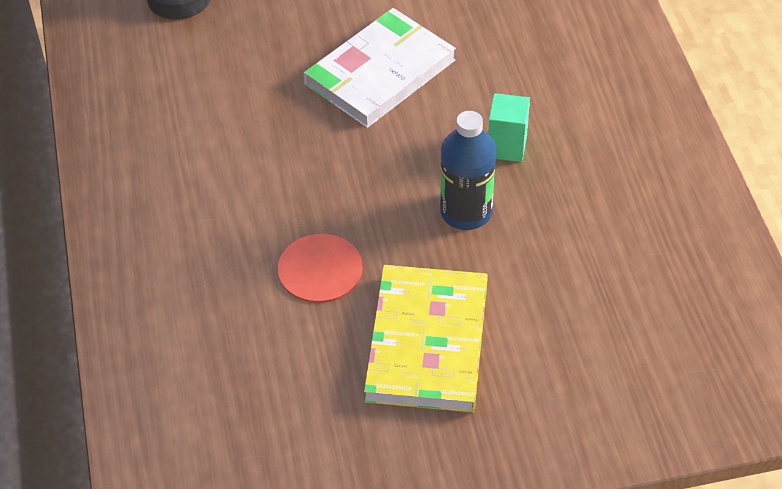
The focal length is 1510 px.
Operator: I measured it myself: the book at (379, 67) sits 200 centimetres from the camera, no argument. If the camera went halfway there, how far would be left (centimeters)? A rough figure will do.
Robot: That would be 100 centimetres.
